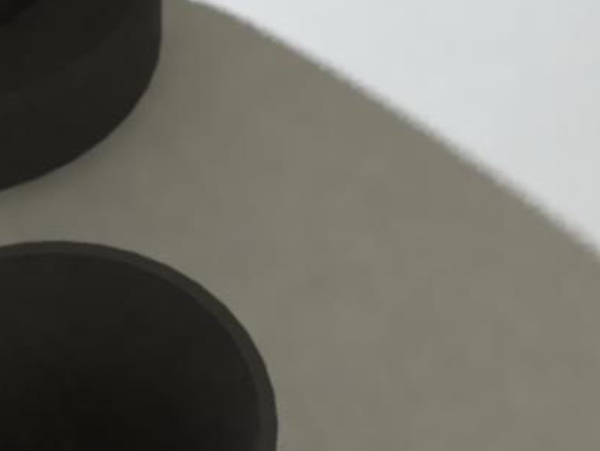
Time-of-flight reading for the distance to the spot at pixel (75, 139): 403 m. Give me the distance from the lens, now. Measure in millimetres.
Roughly 403 mm. The 403 m figure must have the wrong number or unit.

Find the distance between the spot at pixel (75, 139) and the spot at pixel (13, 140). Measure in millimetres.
21 mm.

